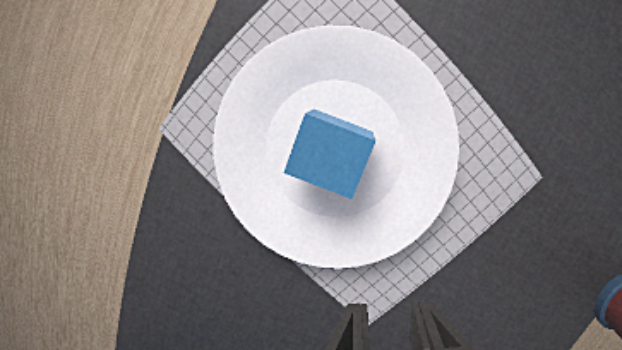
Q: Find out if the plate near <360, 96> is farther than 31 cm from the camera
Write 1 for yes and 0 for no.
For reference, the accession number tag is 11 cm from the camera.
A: 1
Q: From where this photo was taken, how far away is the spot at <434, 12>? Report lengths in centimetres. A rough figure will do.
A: Roughly 34 cm
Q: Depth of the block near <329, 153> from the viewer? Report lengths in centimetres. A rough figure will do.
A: Roughly 32 cm
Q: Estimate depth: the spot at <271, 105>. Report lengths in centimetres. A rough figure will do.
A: Roughly 38 cm
